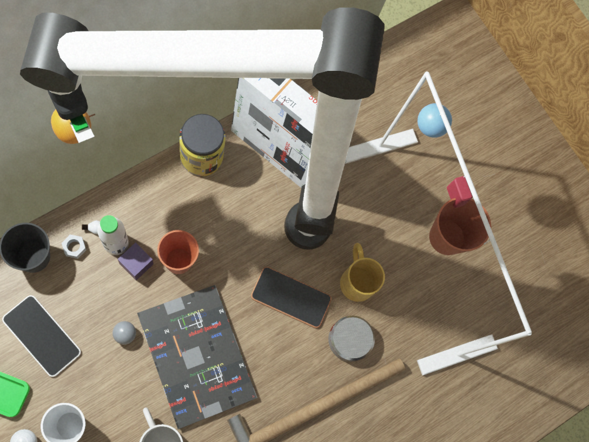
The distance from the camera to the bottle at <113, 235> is 1.48 m.
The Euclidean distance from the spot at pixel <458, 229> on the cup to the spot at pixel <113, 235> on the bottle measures 0.6 m.
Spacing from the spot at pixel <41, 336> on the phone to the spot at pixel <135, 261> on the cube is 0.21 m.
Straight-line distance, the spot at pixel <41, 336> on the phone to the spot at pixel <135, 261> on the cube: 0.21 m.
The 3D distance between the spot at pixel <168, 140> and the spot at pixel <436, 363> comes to 0.96 m.
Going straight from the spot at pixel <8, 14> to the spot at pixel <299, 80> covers 0.62 m.
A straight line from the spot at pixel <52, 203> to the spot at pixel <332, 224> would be 0.91 m long.
